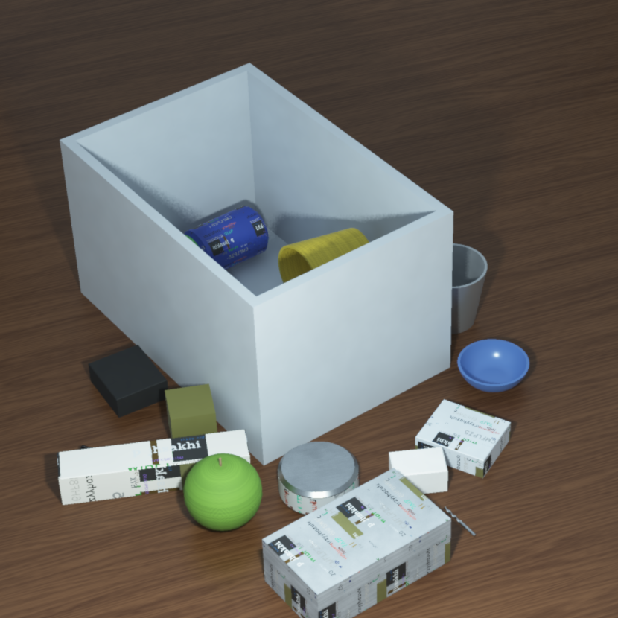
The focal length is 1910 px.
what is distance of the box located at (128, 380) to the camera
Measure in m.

2.12 m

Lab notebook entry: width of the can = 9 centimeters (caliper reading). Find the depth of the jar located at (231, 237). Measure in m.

2.34 m

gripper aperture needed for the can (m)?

0.09 m

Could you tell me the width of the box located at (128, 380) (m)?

0.07 m

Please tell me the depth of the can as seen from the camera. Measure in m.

2.04 m

